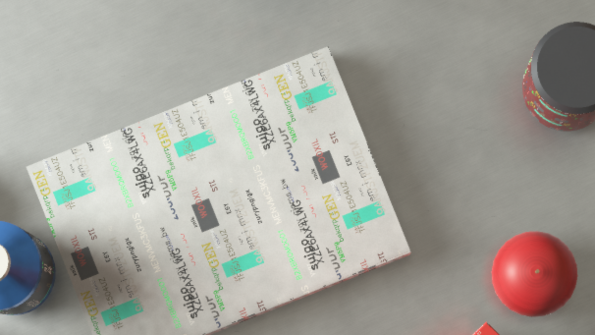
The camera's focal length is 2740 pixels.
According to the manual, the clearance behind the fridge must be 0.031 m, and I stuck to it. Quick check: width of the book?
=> 0.17 m
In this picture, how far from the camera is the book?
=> 2.03 m
